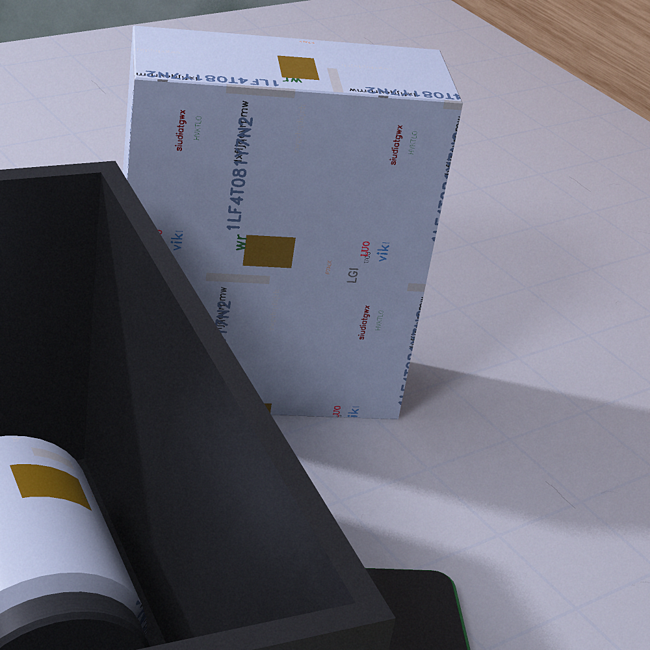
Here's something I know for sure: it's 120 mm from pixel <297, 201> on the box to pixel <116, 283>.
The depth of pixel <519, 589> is 752 mm.
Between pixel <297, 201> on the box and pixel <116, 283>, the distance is 120 mm.
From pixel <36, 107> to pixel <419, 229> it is 437 mm.
